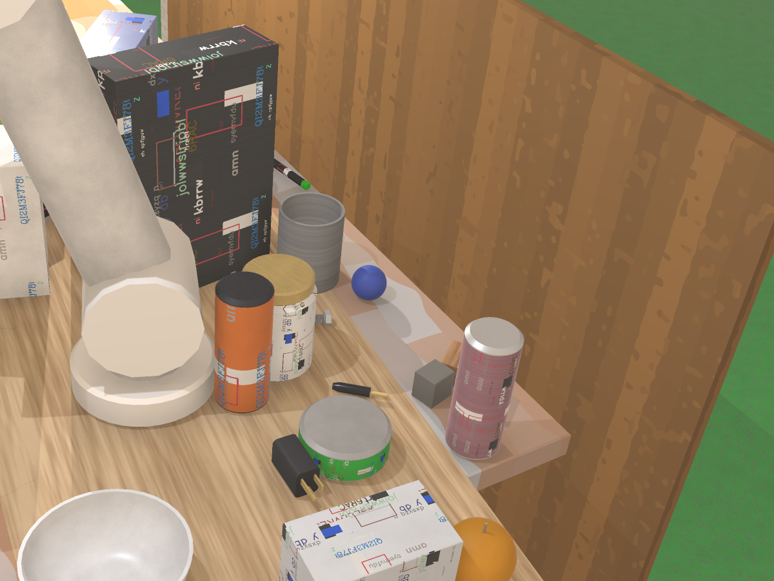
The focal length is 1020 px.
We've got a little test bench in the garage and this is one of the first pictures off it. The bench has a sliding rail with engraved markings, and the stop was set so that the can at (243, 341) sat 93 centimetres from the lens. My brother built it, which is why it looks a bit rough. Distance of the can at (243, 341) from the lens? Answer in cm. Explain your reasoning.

Distance ≈ 93.0 cm (as stated)
There's nothing to calculate: the depth is 93.0 cm.
